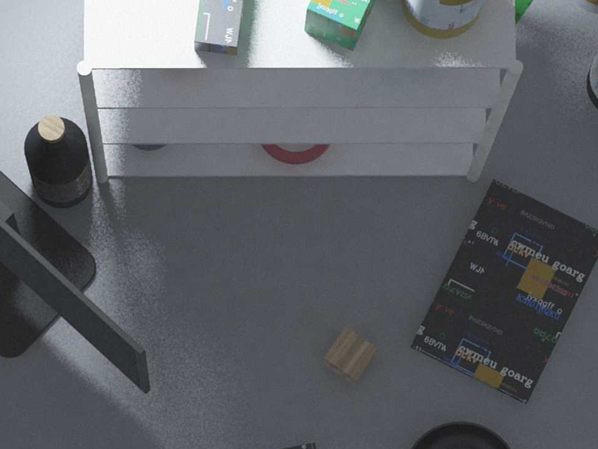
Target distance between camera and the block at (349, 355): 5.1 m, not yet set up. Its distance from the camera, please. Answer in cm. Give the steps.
Actual span ≈ 4.9 cm
Edge pixels: (333, 343), (366, 367)
Apparent span = √((366 − 333)² + (367 − 343)²) = 41 px
Focal length ≈ 3320 px
Depth = focal length × actual span ÷ apparent span = 3320 × 4.9 ÷ 41 = 396.8 cm
